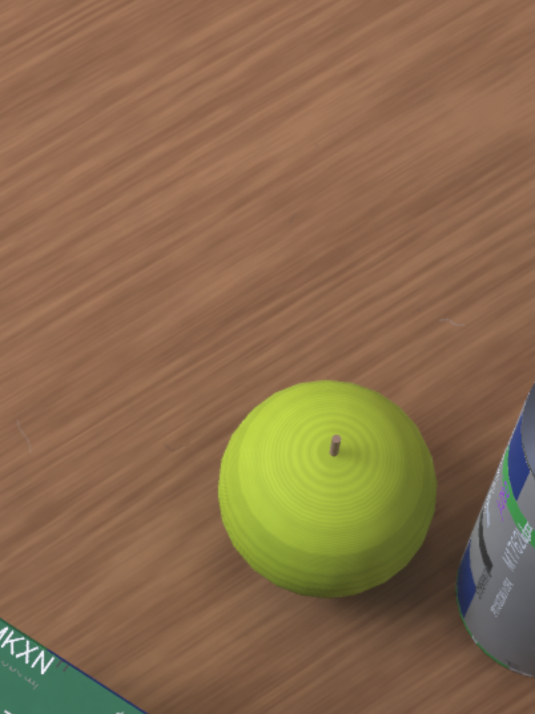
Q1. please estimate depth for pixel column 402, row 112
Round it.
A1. 0.66 metres or so.

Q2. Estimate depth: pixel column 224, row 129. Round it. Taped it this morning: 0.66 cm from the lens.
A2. It looks closer to 0.66 metres, so I'd double-check that 0.66 cm.

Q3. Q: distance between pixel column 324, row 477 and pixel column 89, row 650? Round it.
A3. That's roughly 0.09 metres.

